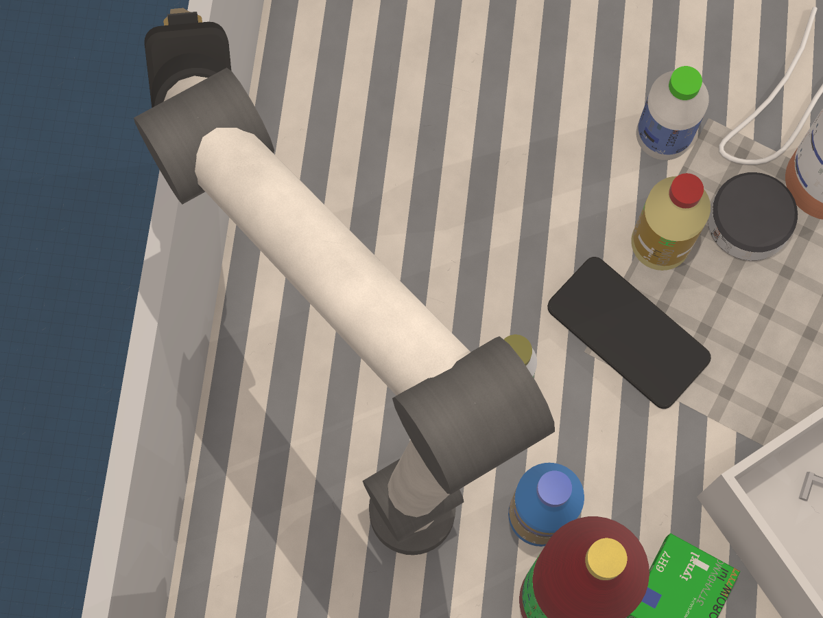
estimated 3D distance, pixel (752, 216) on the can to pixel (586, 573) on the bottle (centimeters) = 50.3
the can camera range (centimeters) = 155
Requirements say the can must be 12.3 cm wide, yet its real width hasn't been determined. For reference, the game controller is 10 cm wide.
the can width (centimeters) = 8.4
